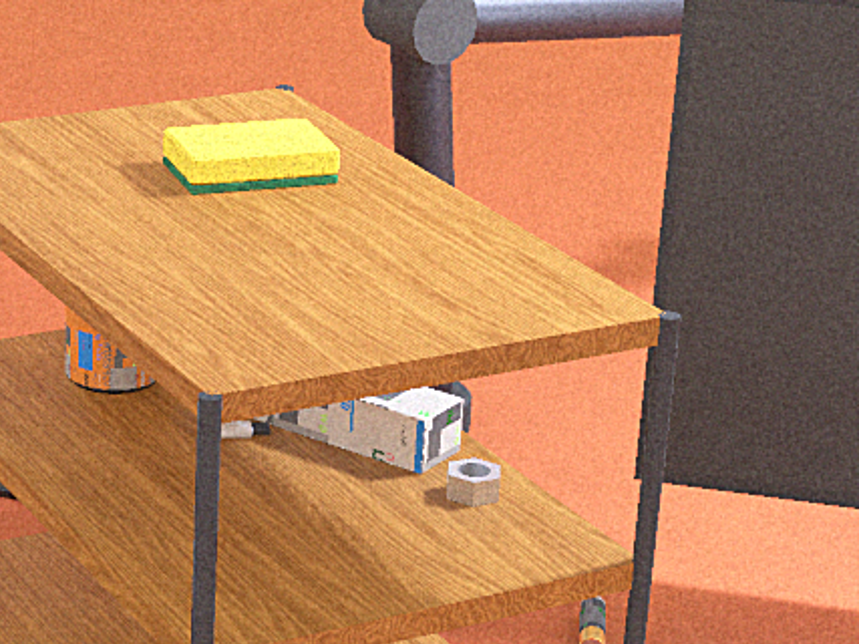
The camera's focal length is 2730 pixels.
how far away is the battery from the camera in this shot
About 1.89m from the camera.
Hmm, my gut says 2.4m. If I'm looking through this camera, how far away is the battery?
Estimated at 1.89m.
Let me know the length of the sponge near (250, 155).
Probably 0.11m.
